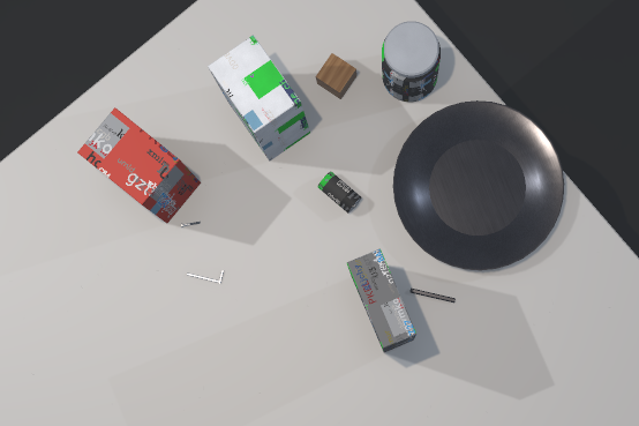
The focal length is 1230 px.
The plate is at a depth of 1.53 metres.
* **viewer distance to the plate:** 1.53 metres
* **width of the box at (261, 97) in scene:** 0.07 metres
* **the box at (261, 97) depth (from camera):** 1.37 metres
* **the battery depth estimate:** 1.51 metres
